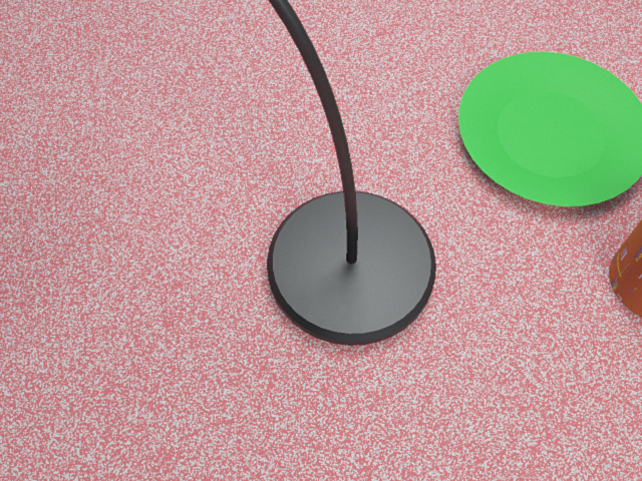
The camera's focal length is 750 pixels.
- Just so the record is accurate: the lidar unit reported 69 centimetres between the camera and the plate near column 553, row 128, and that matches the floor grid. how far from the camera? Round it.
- 69 centimetres
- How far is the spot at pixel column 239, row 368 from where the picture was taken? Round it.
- 58 centimetres
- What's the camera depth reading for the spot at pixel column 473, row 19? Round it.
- 76 centimetres
